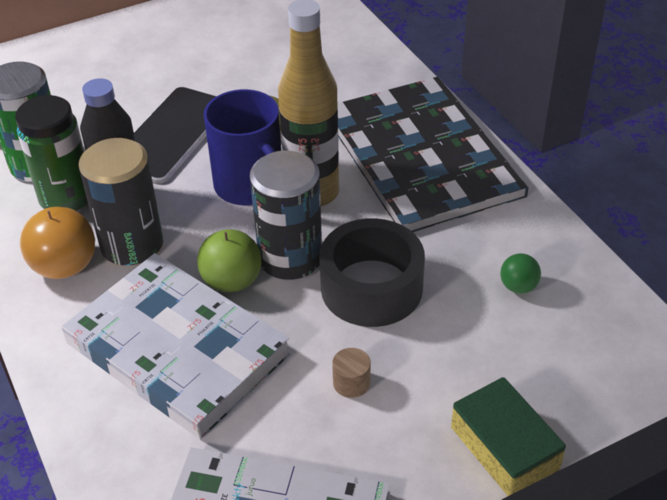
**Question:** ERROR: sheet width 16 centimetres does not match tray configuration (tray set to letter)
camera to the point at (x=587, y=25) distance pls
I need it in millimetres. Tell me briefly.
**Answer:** Roughly 2033 millimeters.

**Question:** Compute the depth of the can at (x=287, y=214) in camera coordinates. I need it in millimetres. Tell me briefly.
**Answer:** Roughly 975 millimeters from the viewpoint.

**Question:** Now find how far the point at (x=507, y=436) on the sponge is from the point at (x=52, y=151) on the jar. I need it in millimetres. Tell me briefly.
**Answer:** Roughly 536 millimeters.

